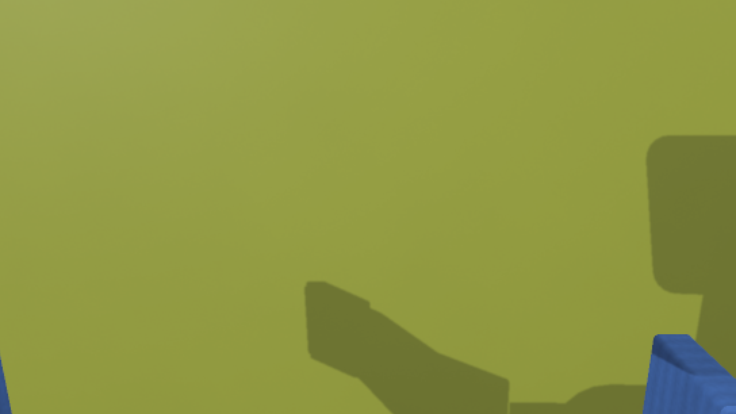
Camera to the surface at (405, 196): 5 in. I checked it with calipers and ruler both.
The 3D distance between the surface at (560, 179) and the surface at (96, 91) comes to 4 in.
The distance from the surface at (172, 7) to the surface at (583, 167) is 4 in.
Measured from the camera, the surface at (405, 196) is 5 in away.
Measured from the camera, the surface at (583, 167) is 5 in away.
